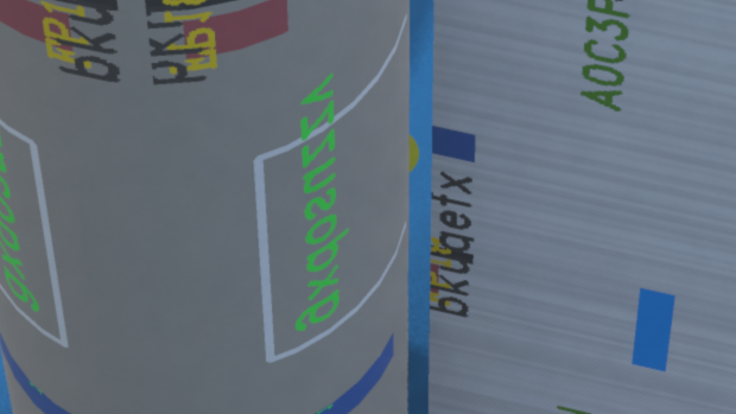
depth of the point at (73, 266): 34.5 cm.
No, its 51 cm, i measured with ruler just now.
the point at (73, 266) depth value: 51 cm.
